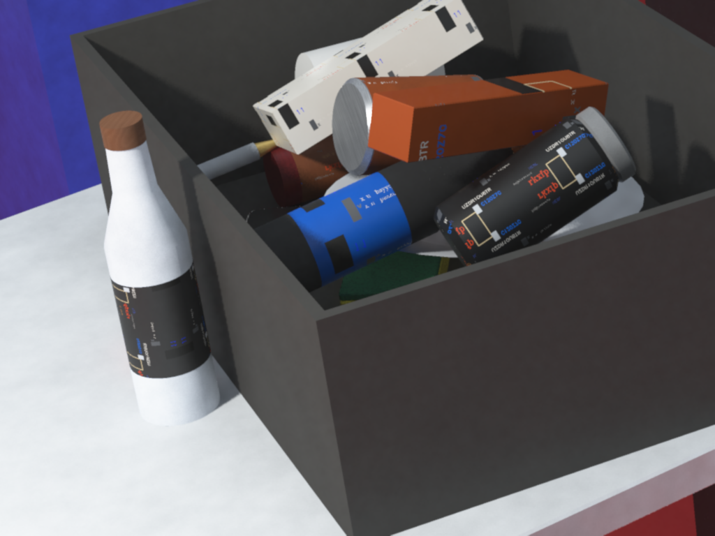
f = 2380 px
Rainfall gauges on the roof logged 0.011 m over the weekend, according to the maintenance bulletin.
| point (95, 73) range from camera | 1.9 m |
